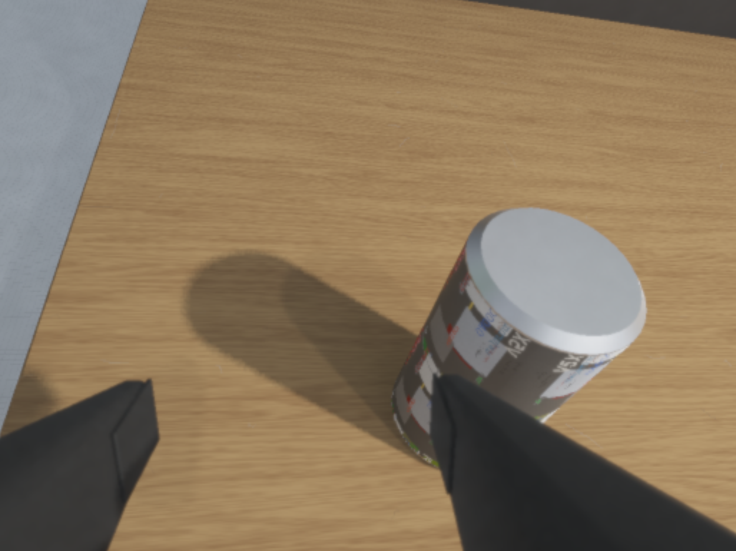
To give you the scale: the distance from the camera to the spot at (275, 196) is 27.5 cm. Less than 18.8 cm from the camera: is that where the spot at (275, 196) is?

no

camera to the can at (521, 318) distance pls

around 12.9 cm

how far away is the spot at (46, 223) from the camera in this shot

around 84.8 cm

